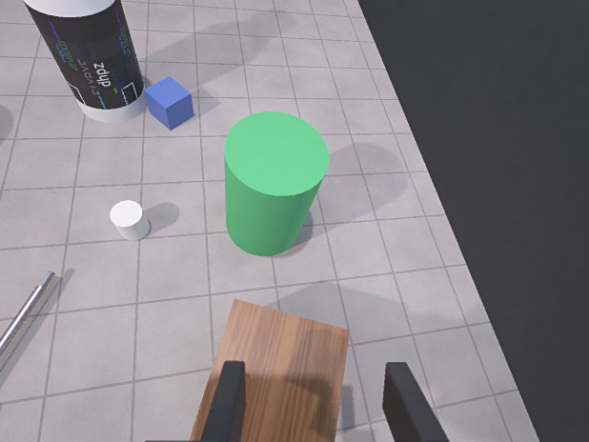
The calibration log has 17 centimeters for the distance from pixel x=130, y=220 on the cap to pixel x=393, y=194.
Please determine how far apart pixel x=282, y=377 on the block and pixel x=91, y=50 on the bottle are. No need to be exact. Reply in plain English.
19 centimeters
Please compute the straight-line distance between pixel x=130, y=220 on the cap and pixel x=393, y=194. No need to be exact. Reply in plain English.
It's 17 centimeters, as stated.
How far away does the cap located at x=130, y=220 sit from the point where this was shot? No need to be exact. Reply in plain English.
17 centimeters.
